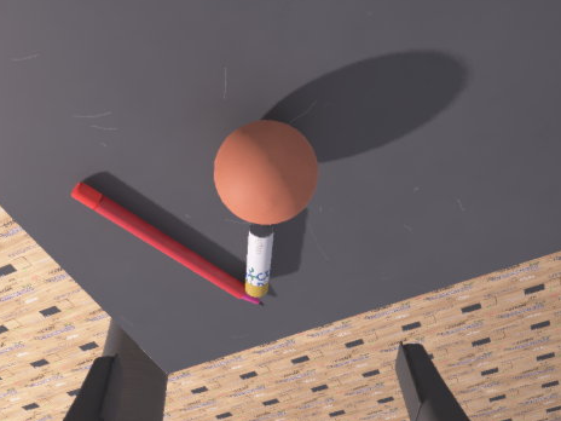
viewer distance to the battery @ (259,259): 28.9 cm
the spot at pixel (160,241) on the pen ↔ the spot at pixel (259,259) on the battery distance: 5.8 cm
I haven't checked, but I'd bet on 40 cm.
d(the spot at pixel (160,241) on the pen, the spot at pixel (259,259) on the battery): 5.8 cm
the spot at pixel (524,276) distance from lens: 140.1 cm
